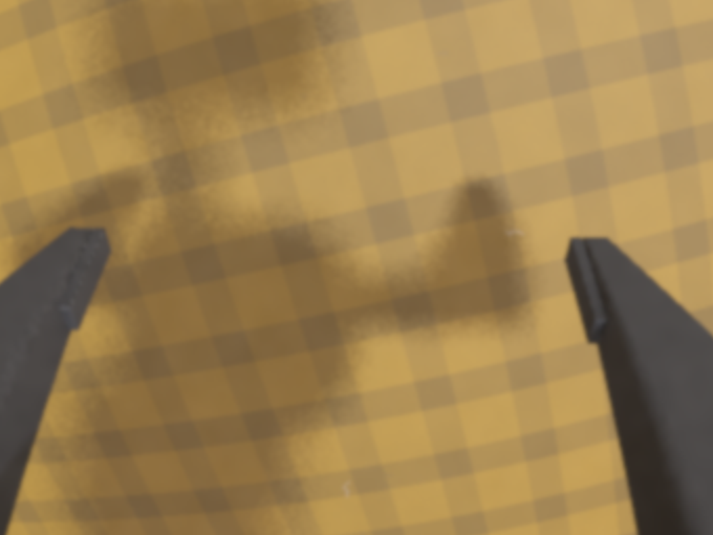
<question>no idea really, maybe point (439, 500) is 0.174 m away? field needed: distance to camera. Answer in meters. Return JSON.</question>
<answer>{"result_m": 0.209}</answer>
